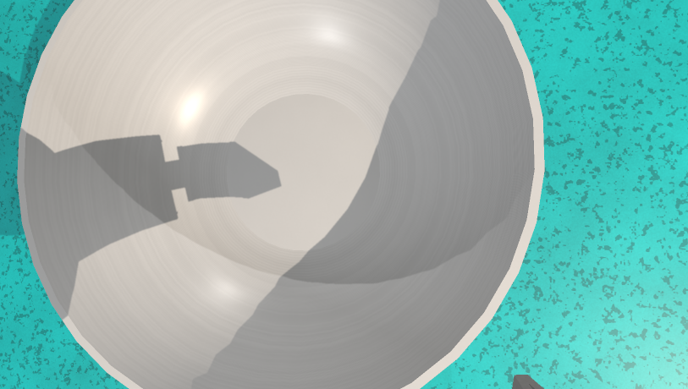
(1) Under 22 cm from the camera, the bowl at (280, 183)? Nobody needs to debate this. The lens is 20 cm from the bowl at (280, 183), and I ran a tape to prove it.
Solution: yep
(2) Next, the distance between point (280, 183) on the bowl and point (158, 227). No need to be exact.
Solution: 5 cm
